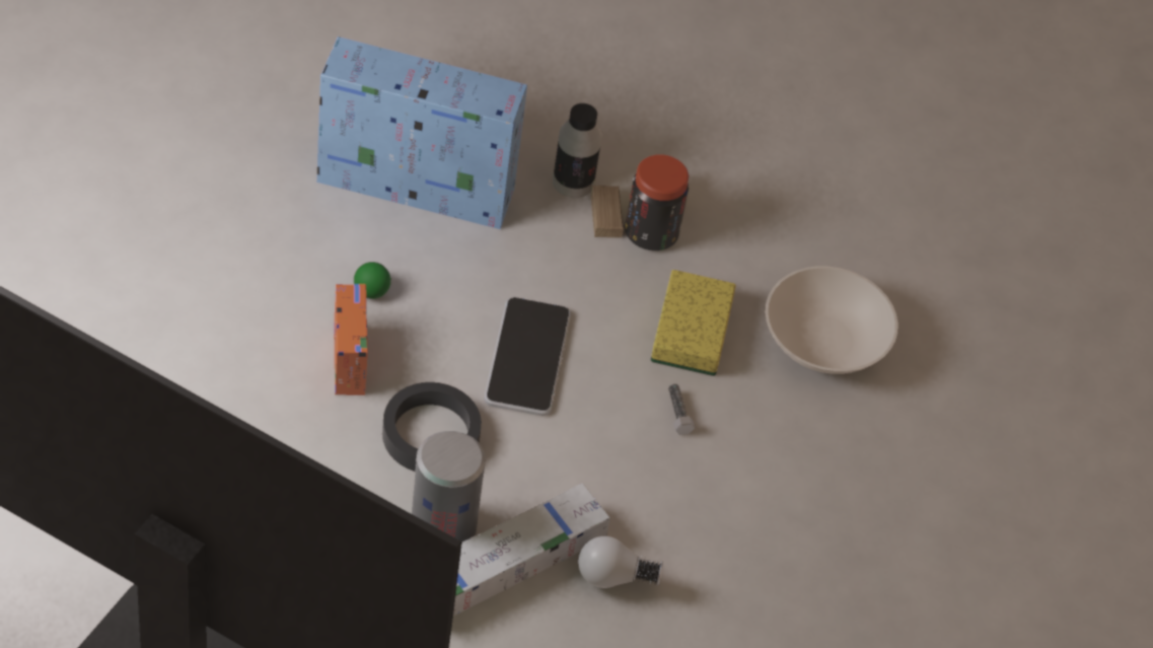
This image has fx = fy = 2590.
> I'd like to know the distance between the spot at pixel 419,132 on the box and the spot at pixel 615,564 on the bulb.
Around 0.53 metres
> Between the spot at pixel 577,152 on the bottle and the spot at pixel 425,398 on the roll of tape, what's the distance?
Around 0.34 metres
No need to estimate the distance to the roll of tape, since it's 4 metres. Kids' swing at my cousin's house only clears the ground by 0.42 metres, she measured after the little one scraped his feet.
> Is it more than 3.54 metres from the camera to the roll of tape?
Yes
